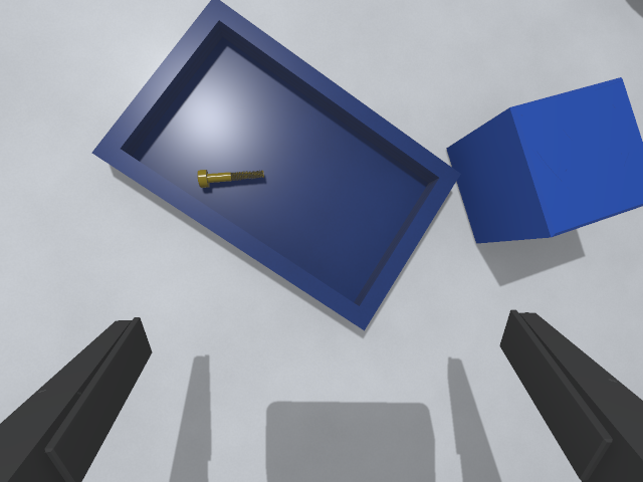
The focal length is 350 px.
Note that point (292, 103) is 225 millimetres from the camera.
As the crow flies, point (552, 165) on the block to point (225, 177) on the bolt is 175 millimetres.
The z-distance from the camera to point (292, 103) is 225 millimetres.
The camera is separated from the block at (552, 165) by 176 millimetres.
